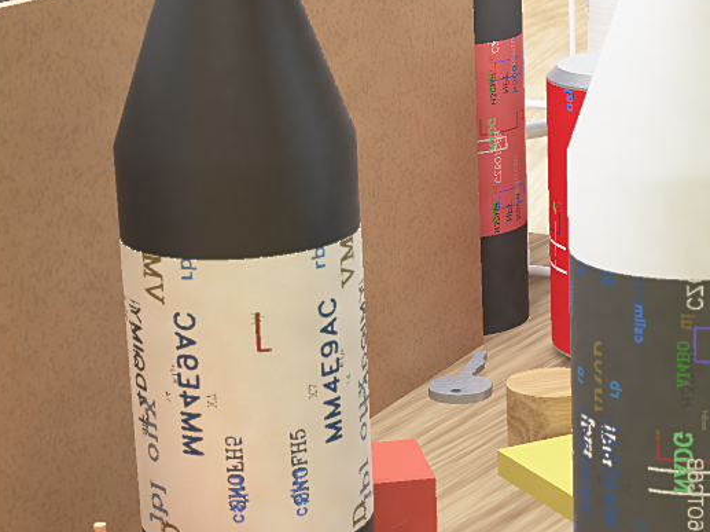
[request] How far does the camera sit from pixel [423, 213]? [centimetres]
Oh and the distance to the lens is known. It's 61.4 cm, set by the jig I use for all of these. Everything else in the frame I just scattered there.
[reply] 61.4 cm
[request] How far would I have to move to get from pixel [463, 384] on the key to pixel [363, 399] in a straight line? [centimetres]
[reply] approx. 18.9 cm
